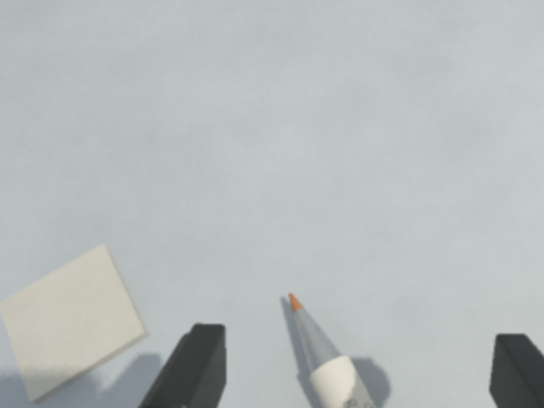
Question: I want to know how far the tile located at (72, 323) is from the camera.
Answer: roughly 9.3 inches

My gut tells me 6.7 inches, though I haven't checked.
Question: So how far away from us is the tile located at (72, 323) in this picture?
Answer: roughly 9.3 inches

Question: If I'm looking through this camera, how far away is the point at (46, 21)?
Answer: roughly 14 inches

